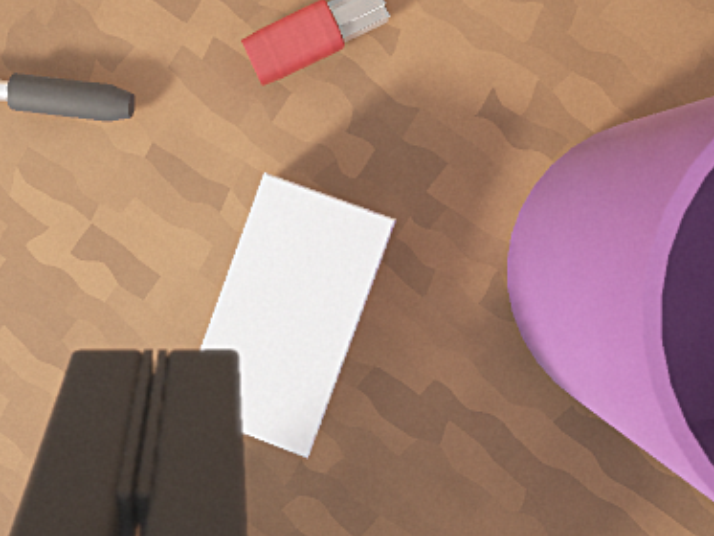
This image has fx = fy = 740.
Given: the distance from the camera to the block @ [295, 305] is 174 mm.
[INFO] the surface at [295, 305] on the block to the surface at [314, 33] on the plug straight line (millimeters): 69
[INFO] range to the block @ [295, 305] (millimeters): 174
